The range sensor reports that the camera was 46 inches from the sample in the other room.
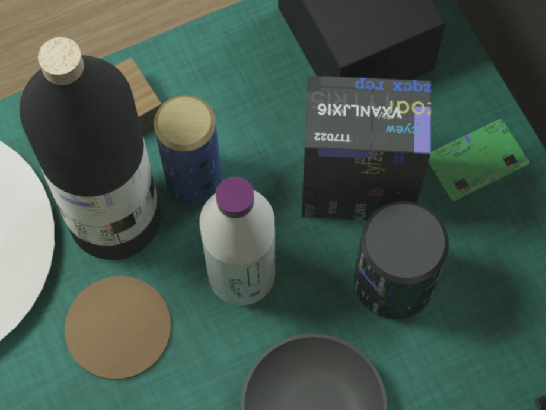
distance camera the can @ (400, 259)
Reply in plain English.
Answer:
40 inches or so.
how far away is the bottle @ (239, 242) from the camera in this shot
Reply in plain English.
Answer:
It's roughly 39 inches from the lens.
